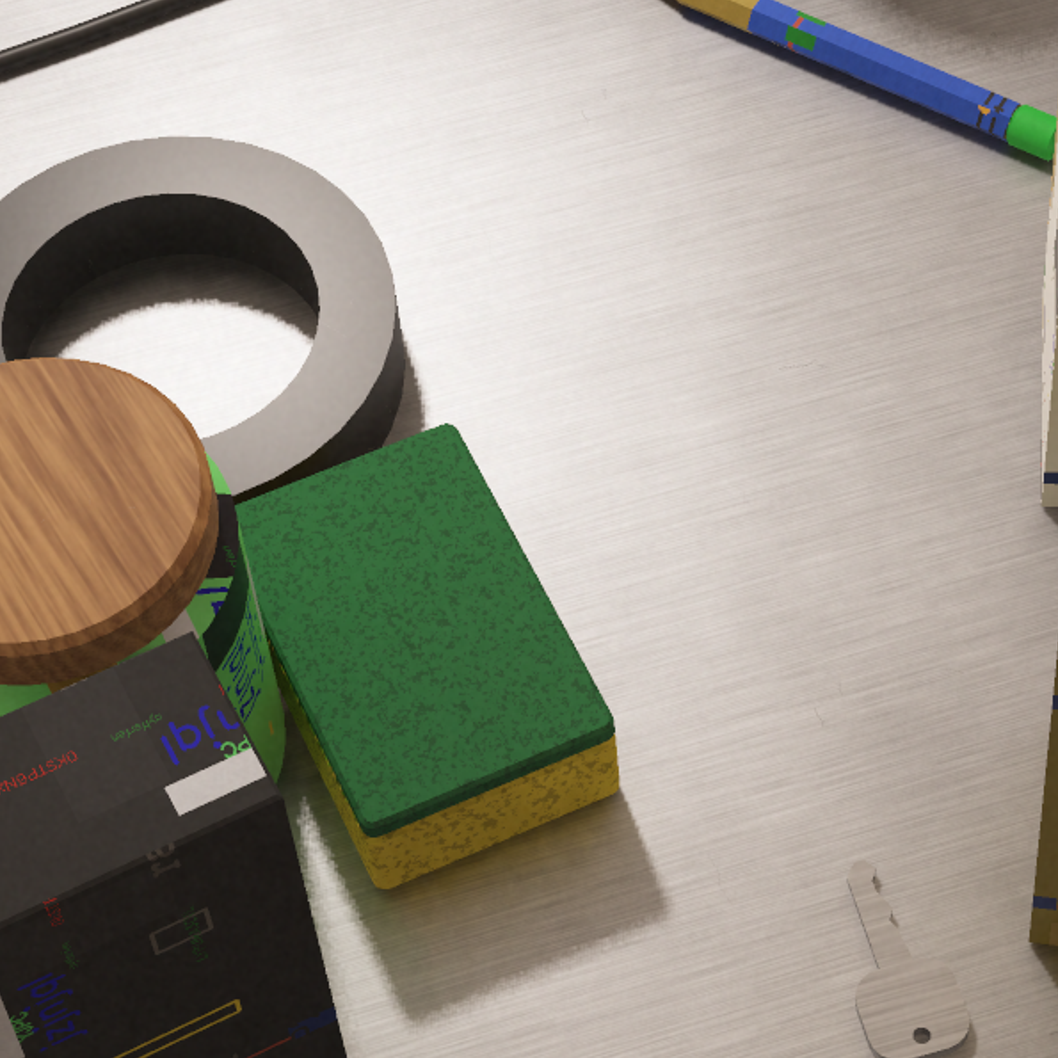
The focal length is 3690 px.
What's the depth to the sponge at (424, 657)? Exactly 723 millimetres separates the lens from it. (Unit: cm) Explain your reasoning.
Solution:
Depth = 72.3 cm, as given
So the depth is 72.3 cm.
